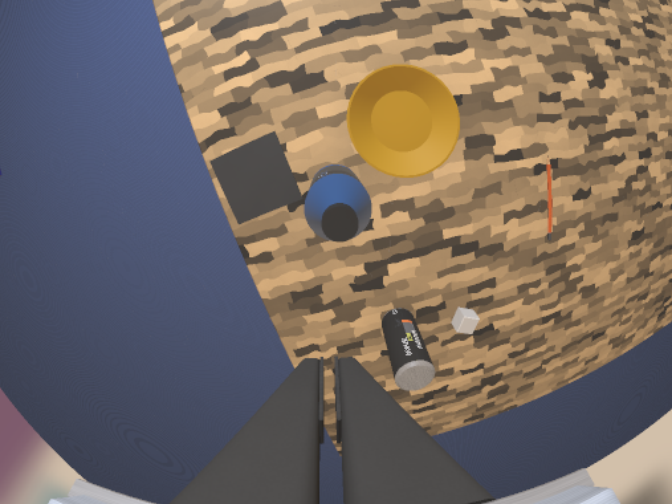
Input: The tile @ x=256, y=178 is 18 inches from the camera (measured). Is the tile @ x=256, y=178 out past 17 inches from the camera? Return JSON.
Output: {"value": true}
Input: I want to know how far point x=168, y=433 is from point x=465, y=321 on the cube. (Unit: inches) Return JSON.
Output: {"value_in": 113}
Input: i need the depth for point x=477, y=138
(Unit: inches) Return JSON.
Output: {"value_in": 17}
